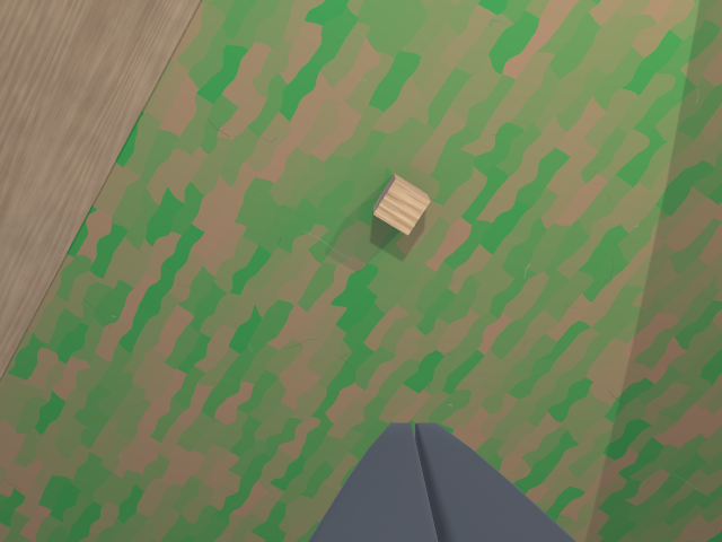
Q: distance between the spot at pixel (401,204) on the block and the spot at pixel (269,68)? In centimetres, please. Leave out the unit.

12.3

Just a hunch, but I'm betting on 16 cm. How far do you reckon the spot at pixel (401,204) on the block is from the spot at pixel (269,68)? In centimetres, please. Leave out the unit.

12.3

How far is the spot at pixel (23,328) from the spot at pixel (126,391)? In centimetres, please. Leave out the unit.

81.6

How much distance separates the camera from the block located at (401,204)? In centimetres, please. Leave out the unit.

35

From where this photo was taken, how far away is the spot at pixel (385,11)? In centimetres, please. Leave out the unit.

34

